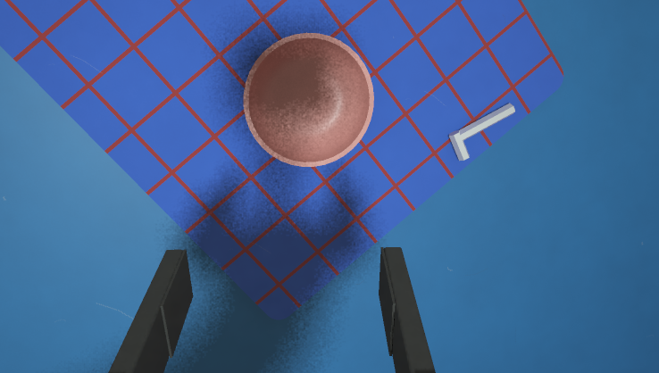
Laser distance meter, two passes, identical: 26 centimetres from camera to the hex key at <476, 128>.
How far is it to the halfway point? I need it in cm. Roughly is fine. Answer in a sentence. That comes to 13 centimetres.
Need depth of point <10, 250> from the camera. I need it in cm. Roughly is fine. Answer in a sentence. The camera is 23 centimetres from point <10, 250>.
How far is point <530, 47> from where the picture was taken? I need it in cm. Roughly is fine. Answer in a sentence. The camera is 26 centimetres from point <530, 47>.
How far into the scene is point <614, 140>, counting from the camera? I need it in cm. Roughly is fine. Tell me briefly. 29 centimetres from the camera.
